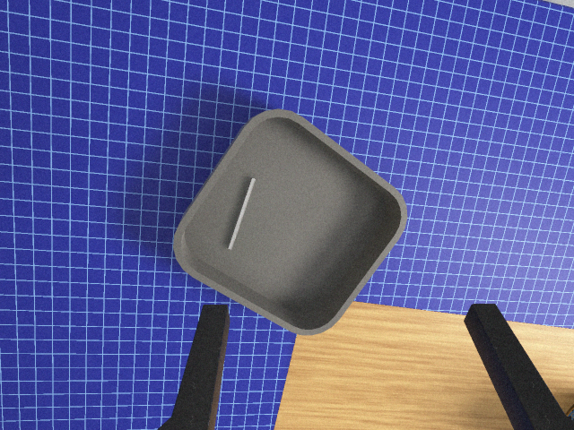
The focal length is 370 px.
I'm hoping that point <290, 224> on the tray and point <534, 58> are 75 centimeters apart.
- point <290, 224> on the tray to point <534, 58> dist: 20 centimeters
